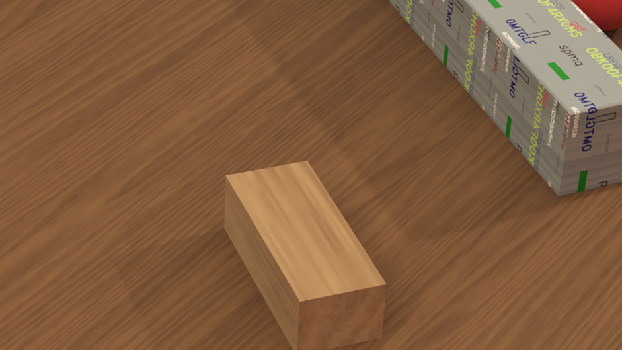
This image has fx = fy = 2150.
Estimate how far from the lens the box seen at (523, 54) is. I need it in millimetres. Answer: Approximately 861 millimeters
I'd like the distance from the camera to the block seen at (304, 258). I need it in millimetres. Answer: Approximately 774 millimeters
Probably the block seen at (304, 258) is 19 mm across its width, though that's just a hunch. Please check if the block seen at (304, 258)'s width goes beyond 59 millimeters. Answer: No
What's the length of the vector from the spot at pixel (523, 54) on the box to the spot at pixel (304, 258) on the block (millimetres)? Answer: Approximately 148 millimeters
